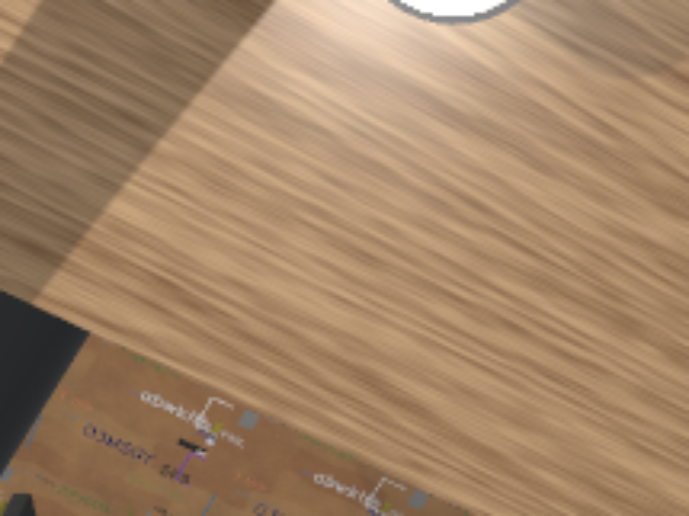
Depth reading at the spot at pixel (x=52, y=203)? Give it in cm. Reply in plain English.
The distance from the camera to the spot at pixel (x=52, y=203) is 56.9 cm.
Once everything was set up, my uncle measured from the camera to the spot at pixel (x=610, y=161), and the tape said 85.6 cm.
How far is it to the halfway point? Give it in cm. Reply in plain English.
It works out to 42.8 cm.
